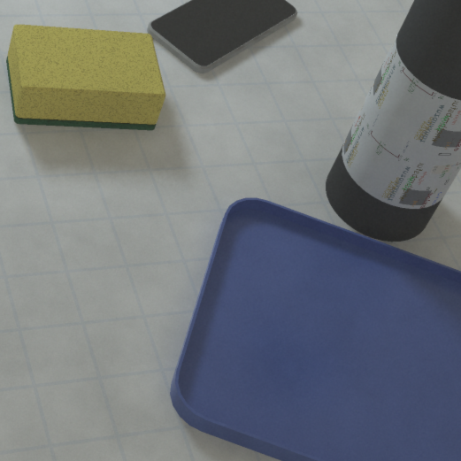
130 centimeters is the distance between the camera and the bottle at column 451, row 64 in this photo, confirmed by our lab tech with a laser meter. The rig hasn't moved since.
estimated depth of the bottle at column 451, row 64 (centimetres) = 130
